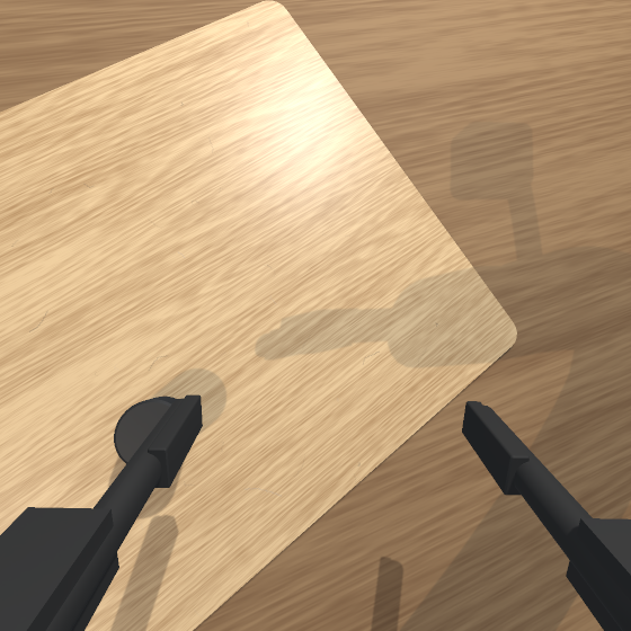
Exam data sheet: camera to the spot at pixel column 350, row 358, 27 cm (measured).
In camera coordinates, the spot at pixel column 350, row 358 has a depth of 27 cm.
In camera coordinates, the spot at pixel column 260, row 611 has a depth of 23.5 cm.
